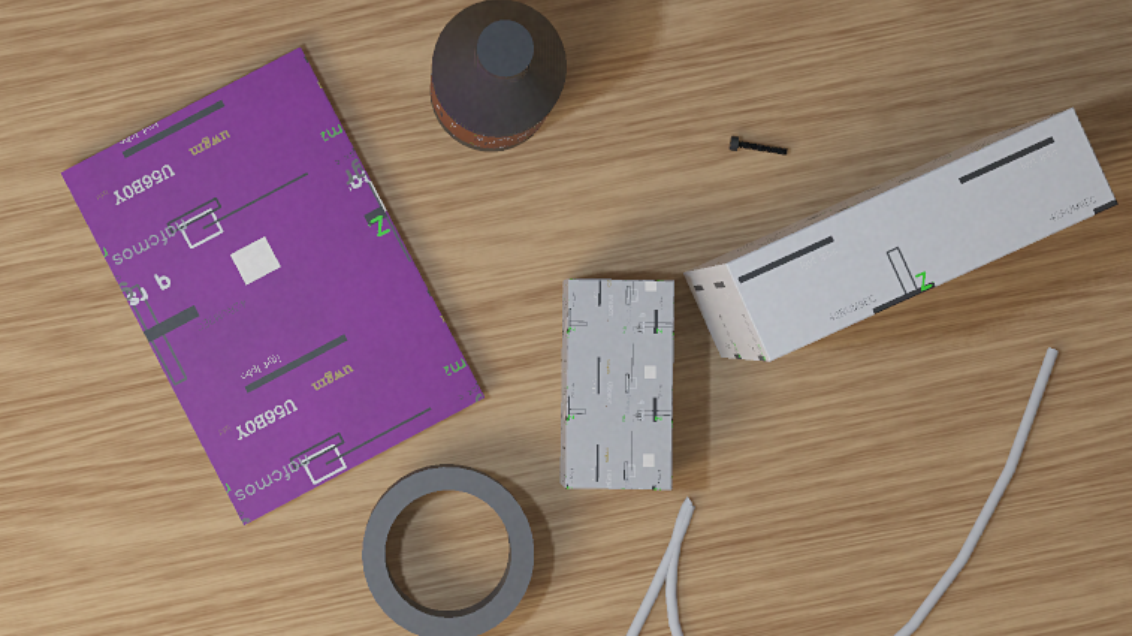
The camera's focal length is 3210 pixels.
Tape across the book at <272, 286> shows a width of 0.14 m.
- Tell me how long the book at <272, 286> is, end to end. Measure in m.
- approximately 0.21 m
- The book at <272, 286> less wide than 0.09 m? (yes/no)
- no
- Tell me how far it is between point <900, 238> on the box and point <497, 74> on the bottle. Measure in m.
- approximately 0.2 m
